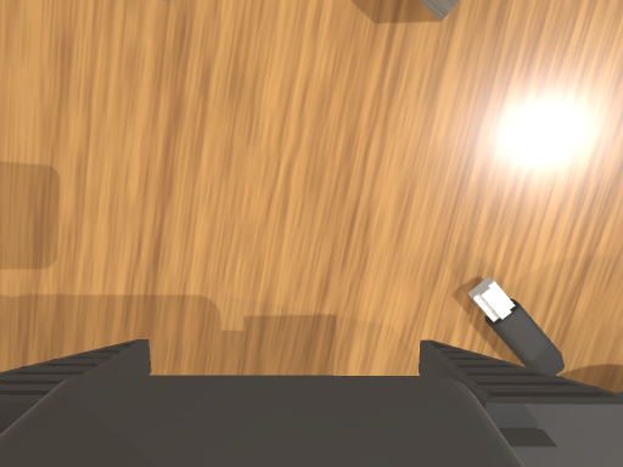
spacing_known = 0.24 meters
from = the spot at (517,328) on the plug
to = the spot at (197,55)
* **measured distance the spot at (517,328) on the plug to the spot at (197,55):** 0.24 meters
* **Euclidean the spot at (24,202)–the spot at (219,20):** 0.16 meters
